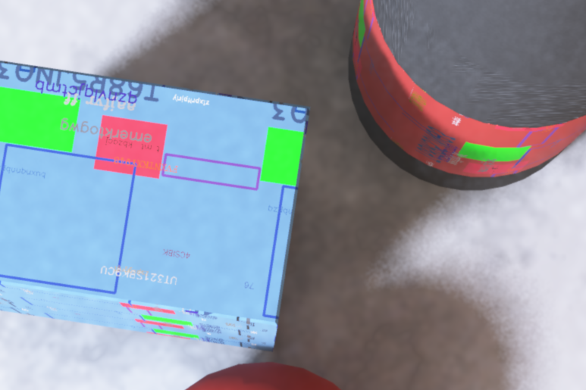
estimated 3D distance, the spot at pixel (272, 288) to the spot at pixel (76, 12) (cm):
21
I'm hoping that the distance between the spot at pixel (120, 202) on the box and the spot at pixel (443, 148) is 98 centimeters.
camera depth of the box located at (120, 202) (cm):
62
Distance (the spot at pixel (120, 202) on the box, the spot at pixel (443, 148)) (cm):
13
